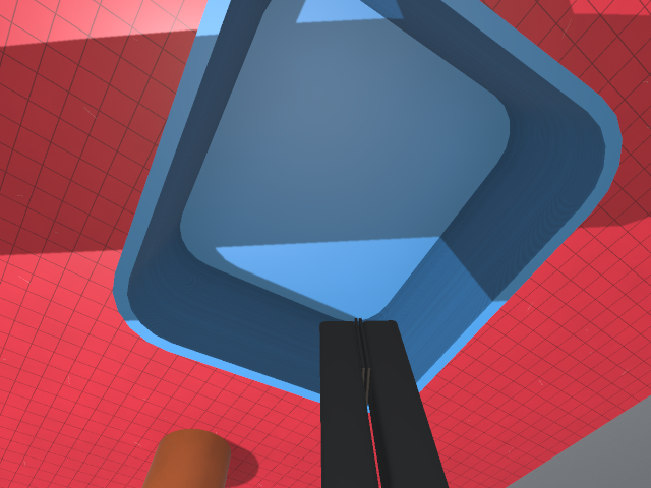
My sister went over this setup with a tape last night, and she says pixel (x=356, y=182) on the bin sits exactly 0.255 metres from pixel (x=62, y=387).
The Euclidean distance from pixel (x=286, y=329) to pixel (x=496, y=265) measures 0.113 metres.
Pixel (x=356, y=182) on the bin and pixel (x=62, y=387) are 0.255 metres apart.
